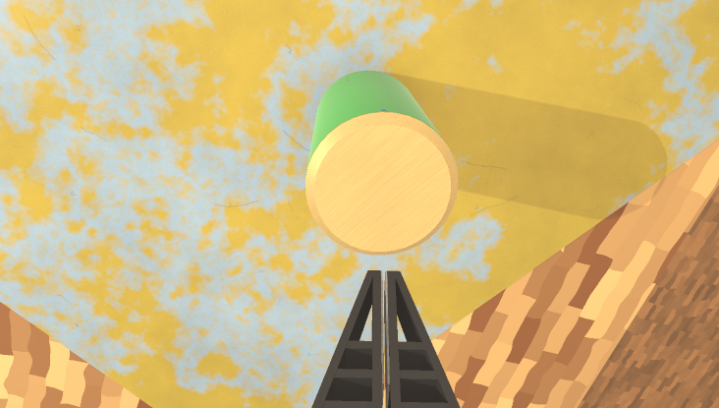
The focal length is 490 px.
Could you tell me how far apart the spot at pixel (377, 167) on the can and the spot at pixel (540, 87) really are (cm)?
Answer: It comes to 16.8 centimeters.
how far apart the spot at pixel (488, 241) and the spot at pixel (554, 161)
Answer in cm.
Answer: Around 7.3 centimeters, point to point.
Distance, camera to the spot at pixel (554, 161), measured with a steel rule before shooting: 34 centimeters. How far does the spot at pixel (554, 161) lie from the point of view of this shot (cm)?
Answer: Based on your figure, 34 centimeters.
